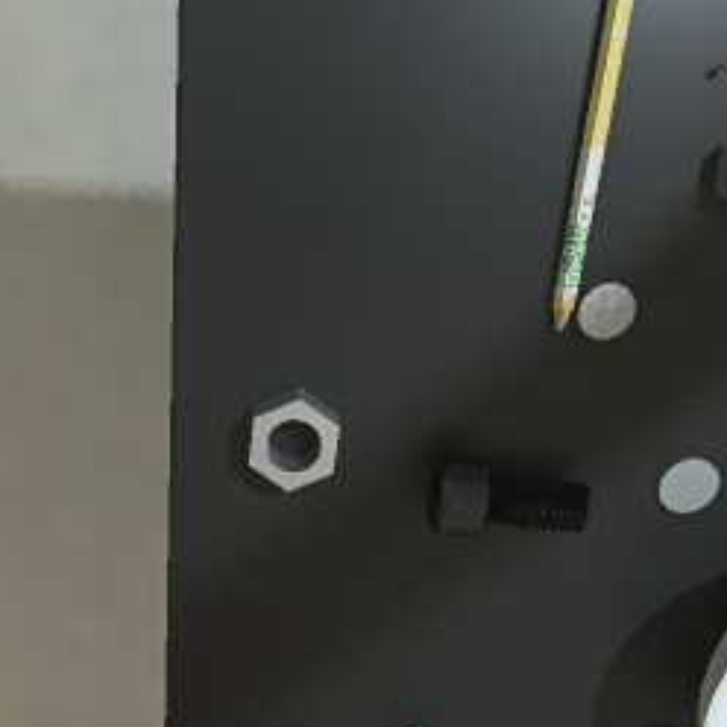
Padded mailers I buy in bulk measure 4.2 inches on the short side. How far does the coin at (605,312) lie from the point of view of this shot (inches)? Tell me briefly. Around 13.3 inches.
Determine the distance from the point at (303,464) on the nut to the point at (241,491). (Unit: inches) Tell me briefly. About 1.2 inches.
